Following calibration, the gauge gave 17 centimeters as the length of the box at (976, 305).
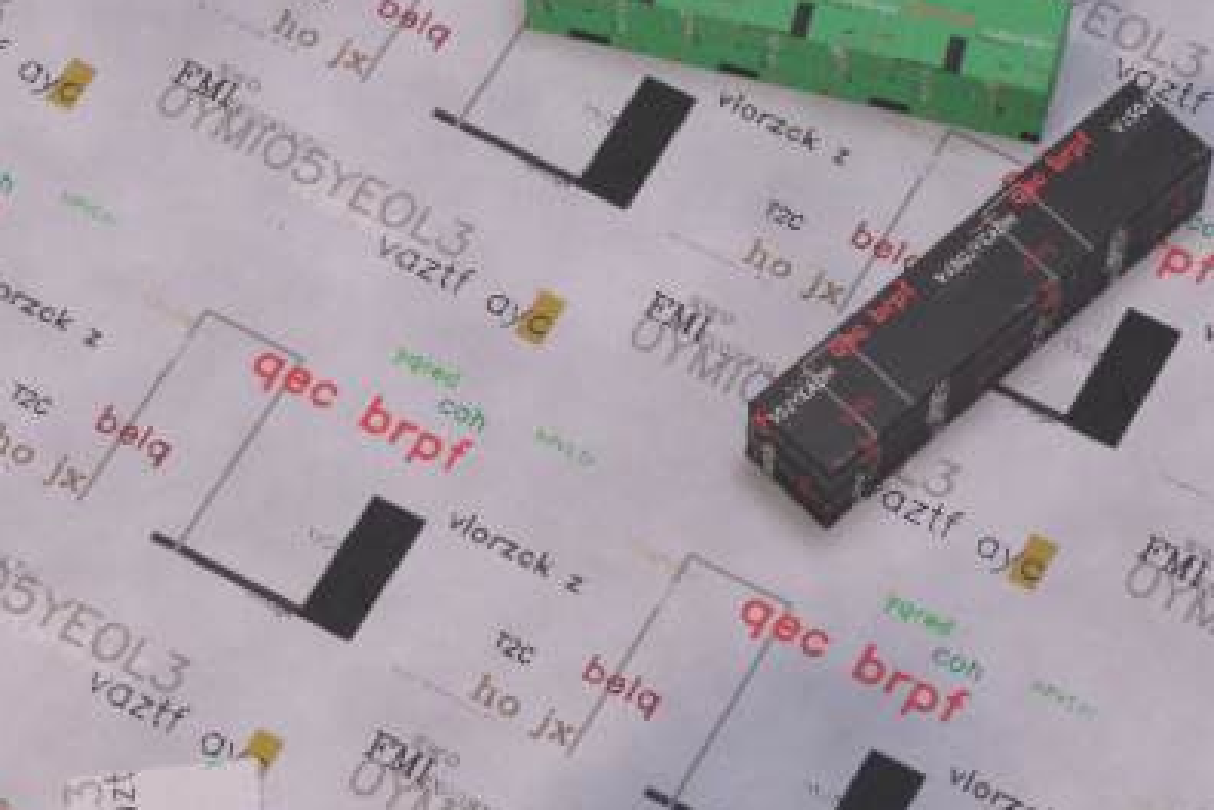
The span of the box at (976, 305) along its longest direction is 17 centimeters.
